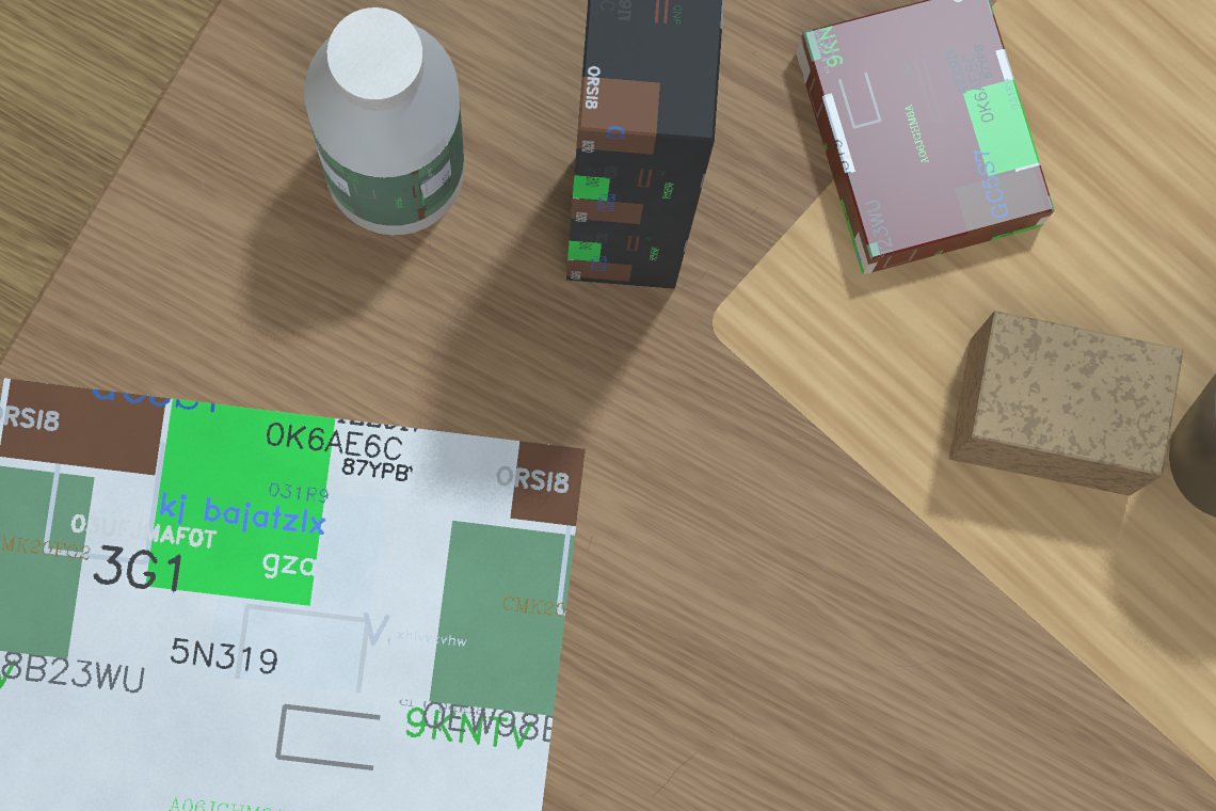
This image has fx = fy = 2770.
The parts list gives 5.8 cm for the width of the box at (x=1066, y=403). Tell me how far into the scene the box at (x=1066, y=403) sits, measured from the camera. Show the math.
Real span = 5.8 cm (given)
Endpoints: (962, 383), (1170, 424)
Apparent span = √((1170 − 962)² + (424 − 383)²) = 212 px
Depth = focal length × real span / apparent span = 2770 × 5.8 / 212 = 75.8 cm
